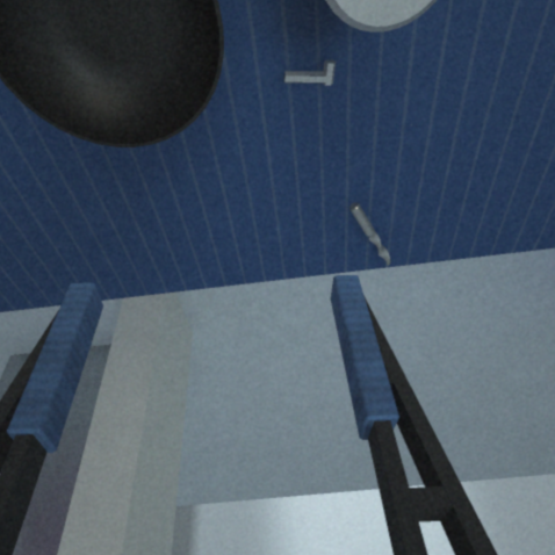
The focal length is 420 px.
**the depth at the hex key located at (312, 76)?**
0.345 meters

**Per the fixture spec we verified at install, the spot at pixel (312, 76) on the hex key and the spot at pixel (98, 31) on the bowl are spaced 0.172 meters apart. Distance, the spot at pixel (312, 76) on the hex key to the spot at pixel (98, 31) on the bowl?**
0.172 meters

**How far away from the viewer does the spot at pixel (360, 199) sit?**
0.452 meters

